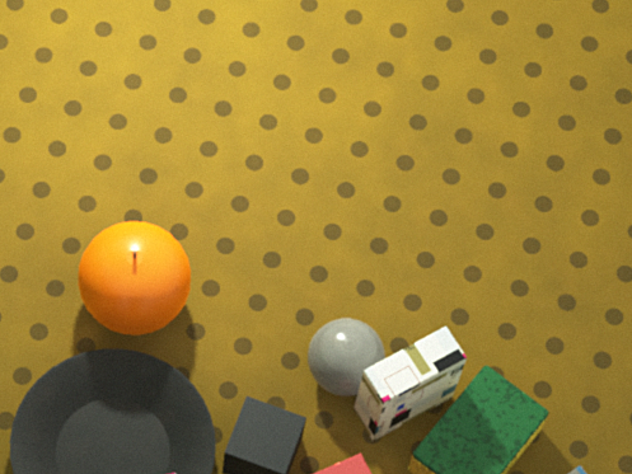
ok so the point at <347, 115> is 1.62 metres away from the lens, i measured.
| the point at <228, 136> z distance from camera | 1.61 metres |
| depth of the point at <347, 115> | 1.62 metres |
